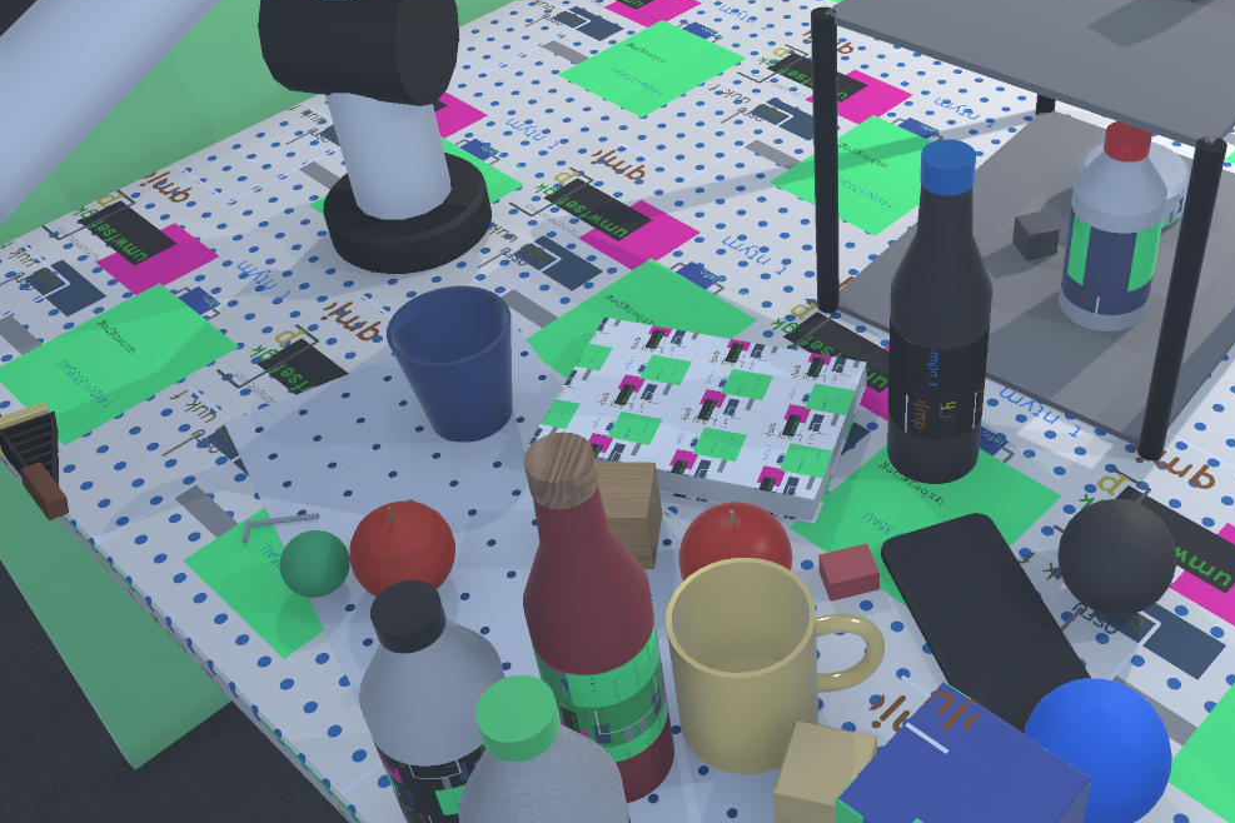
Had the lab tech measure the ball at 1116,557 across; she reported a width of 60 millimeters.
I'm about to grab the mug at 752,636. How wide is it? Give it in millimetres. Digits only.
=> 96
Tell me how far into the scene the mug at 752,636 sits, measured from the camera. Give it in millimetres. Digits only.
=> 736
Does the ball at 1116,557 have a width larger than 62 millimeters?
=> no
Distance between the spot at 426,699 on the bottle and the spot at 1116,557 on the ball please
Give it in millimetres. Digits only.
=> 351
